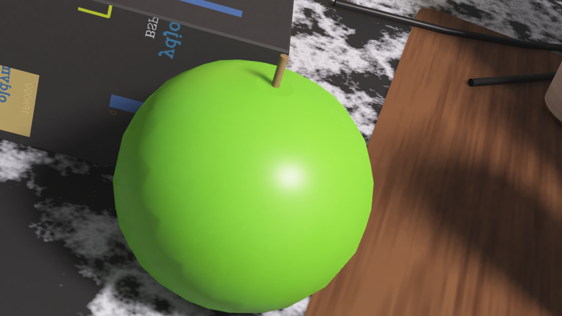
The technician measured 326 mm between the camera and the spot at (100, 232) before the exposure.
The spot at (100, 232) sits 326 mm from the camera.
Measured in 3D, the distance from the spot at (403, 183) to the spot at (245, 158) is 151 mm.
